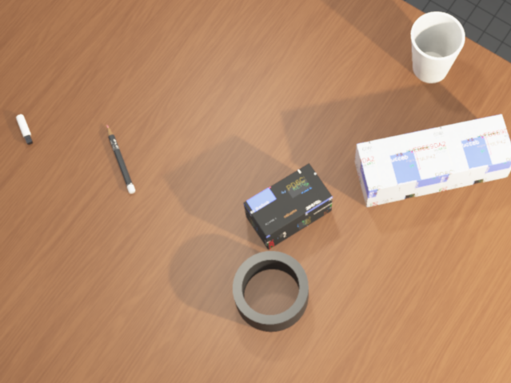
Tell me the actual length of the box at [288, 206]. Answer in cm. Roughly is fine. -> 11 centimetres
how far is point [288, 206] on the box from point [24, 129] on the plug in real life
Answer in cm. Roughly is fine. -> 40 centimetres
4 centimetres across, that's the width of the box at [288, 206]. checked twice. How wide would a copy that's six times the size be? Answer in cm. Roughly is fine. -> 24 centimetres
